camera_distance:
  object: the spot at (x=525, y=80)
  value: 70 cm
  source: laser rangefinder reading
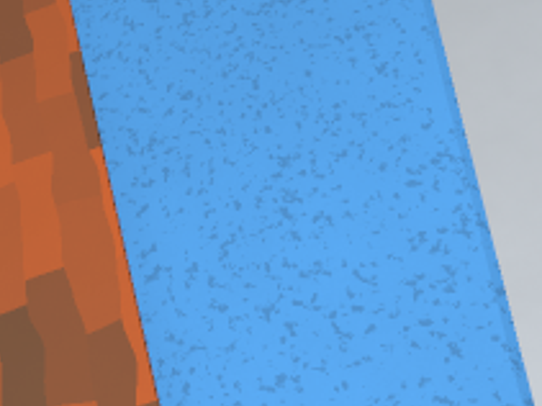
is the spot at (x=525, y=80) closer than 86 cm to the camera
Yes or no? yes
